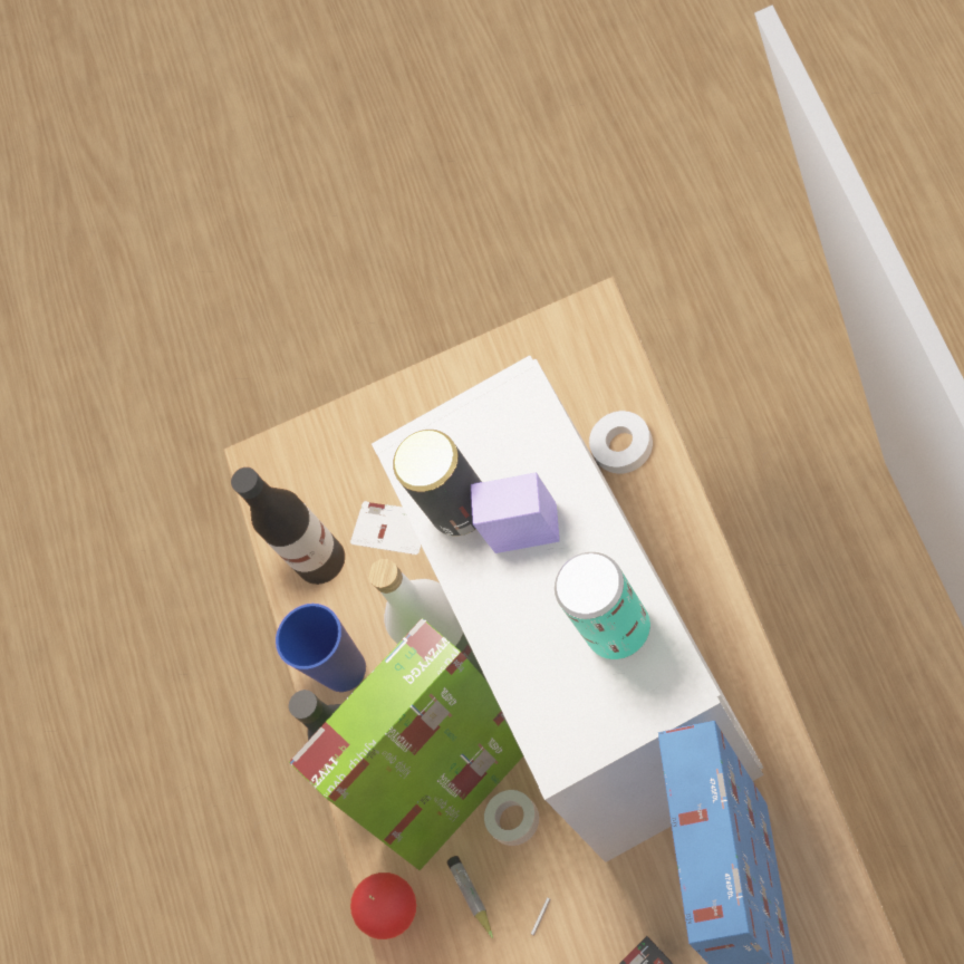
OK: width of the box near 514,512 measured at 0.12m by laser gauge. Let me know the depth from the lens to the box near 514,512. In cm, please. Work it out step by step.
Physical size ≈ 12.0 cm (as stated)
Edges: (473, 520), (556, 505)
Size in pixels = √((556 − 473)² + (520 − 505)²) = 84 px
Focal length ≈ 2120 px
Distance = focal length × physical size ÷ size in pixels = 2120 × 12.0 ÷ 84 = 302.9 cm
